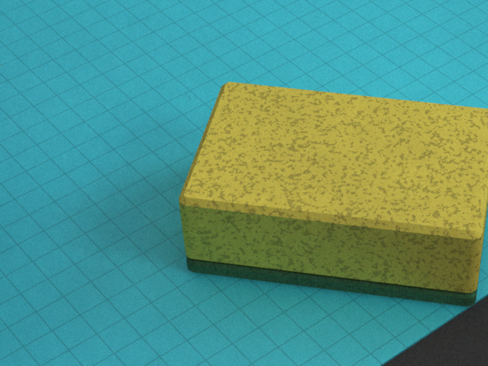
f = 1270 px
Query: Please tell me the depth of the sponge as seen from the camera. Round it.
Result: 43 cm
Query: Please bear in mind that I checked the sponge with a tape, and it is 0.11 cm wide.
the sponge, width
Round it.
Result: That 0.11 cm doesn't fit this picture. I'd estimate 10 cm.
